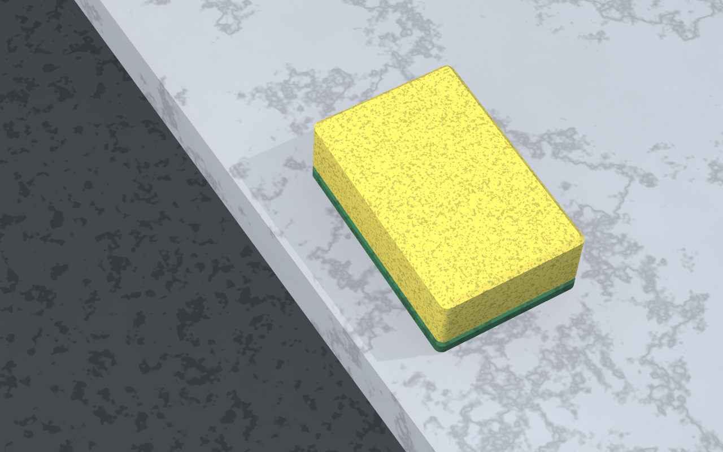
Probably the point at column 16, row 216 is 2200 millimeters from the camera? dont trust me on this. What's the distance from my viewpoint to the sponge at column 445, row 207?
Estimated at 724 millimeters.
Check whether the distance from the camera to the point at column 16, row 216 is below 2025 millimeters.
Yep
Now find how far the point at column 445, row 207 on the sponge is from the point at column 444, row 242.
Roughly 15 millimeters in a straight line.
